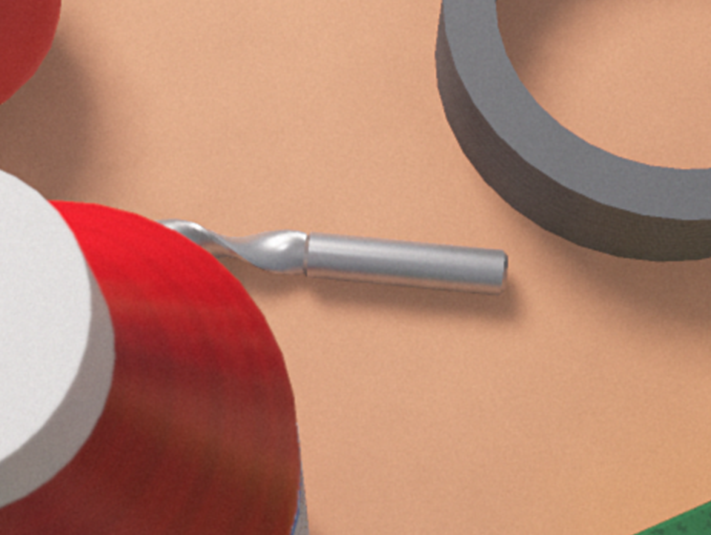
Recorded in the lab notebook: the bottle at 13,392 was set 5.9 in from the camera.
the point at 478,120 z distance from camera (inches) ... 14.9
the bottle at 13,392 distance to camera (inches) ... 5.9
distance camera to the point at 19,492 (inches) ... 6.4
